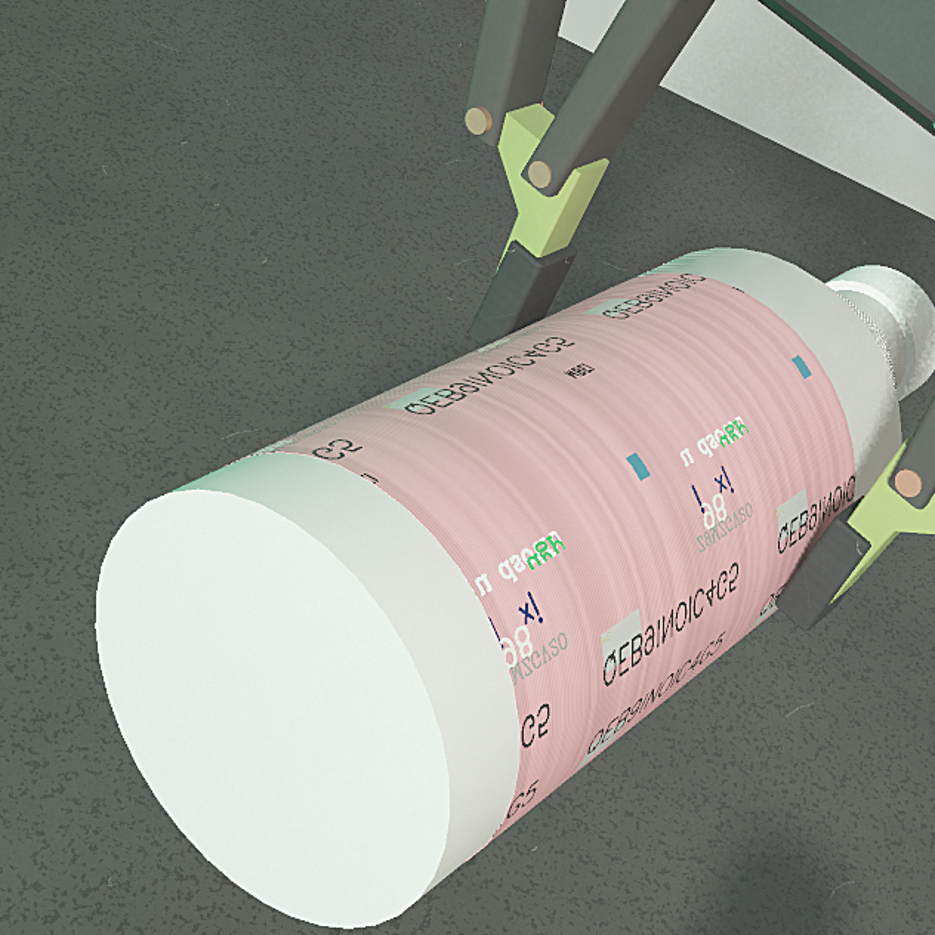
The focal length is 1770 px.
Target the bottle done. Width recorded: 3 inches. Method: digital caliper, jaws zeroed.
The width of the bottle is 3 inches.
